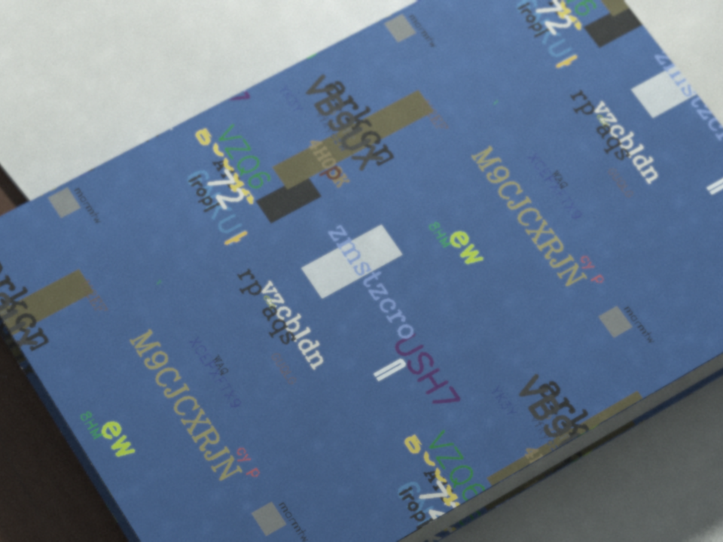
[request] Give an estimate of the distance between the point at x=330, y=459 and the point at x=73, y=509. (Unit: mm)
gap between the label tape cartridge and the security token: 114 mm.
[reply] They're about 64 mm apart.
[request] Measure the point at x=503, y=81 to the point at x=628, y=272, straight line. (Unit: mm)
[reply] Looks like 61 mm.
